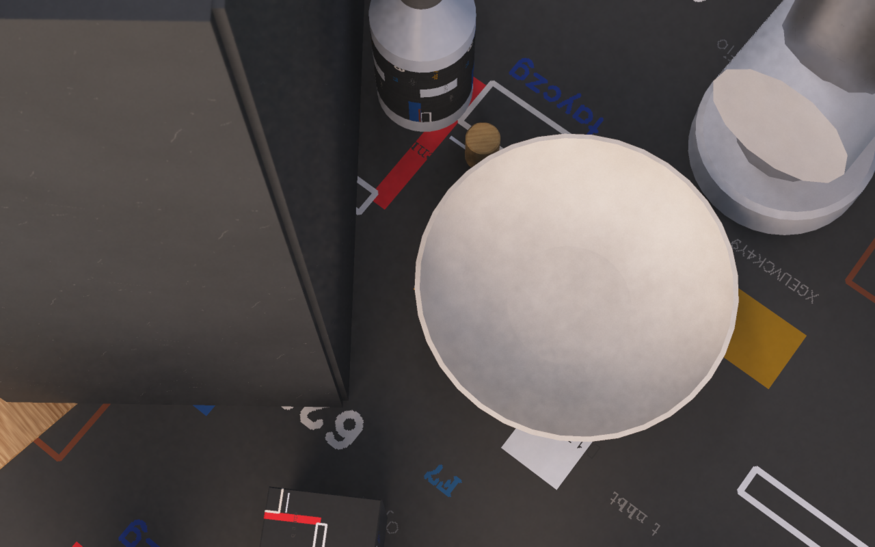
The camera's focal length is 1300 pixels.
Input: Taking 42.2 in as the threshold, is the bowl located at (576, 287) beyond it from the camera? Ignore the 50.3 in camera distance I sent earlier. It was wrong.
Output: No
